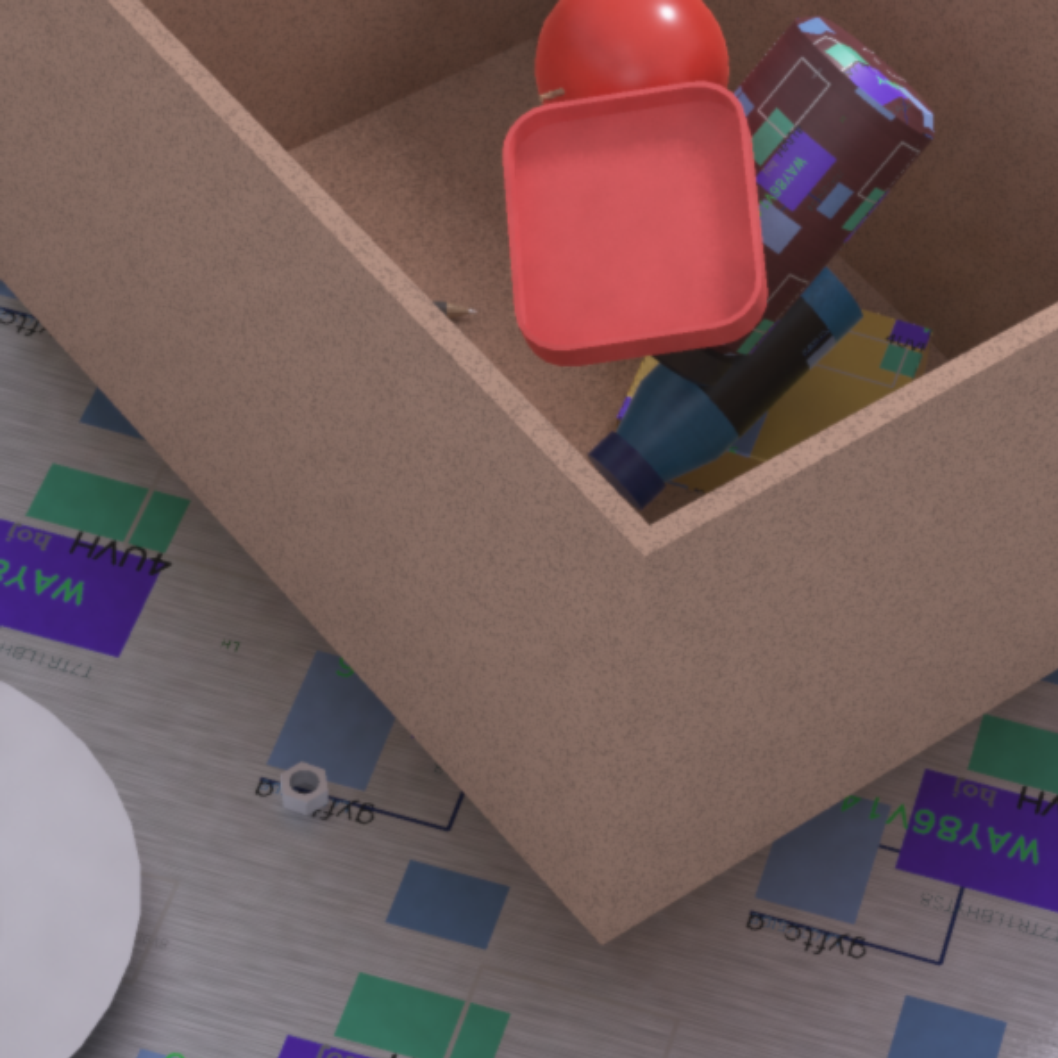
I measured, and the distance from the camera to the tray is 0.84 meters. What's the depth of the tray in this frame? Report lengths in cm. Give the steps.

Distance: about 84.0 cm (as stated)
So the depth is 84.0 cm.
